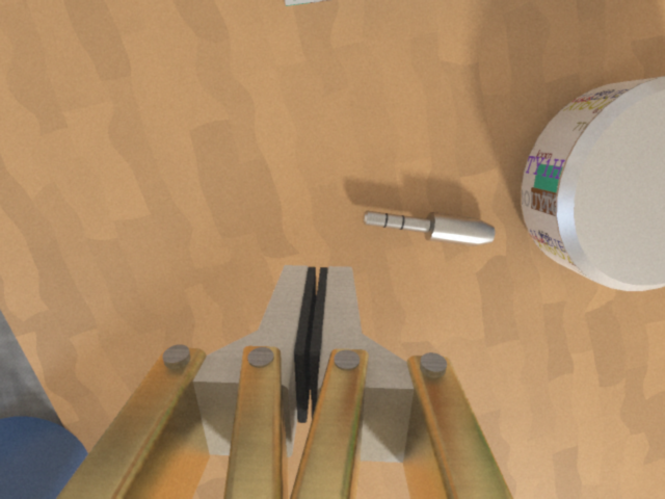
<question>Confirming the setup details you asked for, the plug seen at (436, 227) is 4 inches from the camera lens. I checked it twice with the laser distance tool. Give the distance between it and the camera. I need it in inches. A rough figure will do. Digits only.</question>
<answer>4</answer>
